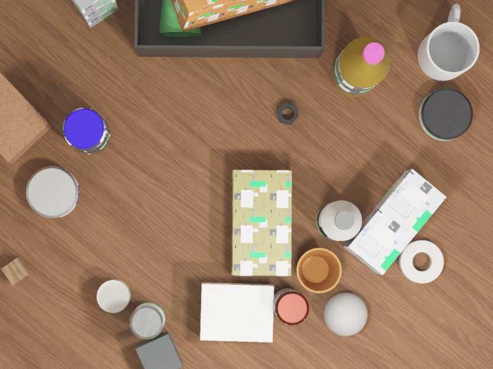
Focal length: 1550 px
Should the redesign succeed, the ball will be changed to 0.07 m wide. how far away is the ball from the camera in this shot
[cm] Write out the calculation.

True size ≈ 6.8 cm
Opposite edges: (324, 314), (366, 314)
Size in the image = 366 - 324 = 42 px
Distance = focal length * true size / size in the image = 1550 * 6.8 / 42 = 251.0 cm
